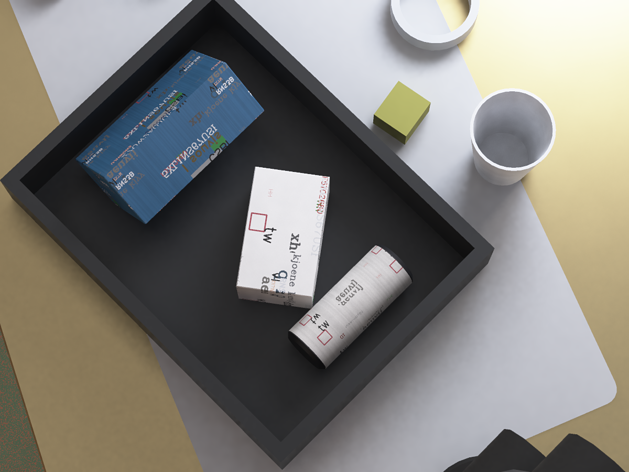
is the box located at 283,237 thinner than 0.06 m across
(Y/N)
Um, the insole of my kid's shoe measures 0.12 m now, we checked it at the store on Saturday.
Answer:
N
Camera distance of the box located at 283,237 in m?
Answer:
1.81 m
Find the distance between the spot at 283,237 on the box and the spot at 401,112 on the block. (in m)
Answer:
0.19 m
